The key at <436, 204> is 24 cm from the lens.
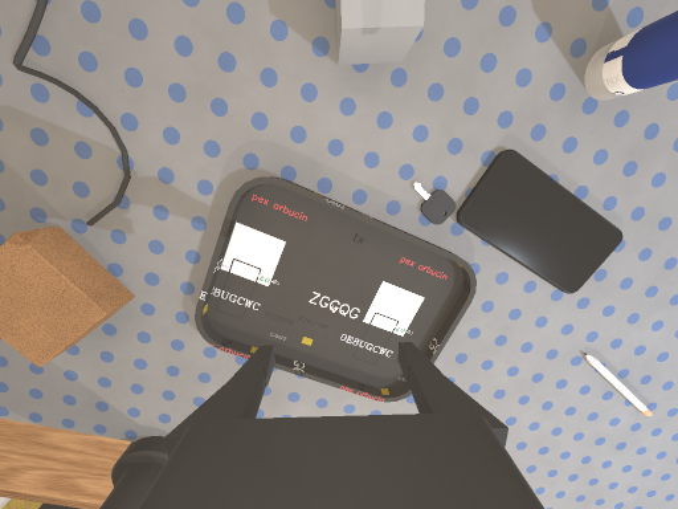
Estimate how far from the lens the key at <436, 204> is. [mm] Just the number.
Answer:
240
